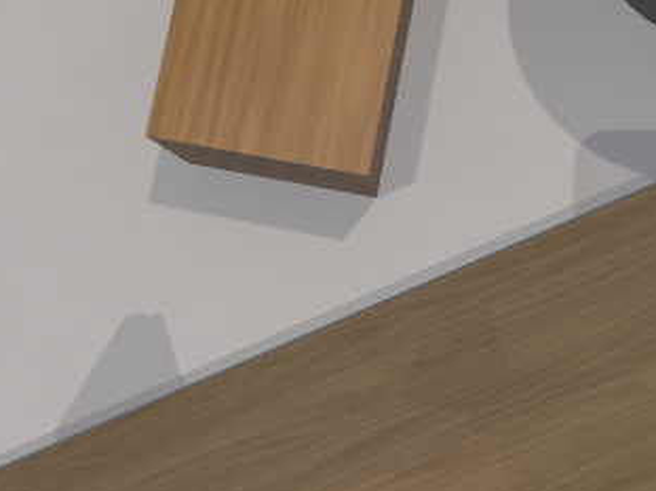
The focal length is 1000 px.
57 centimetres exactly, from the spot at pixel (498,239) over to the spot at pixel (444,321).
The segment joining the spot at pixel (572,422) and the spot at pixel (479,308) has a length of 10 centimetres.
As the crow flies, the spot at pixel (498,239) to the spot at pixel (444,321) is 57 centimetres.
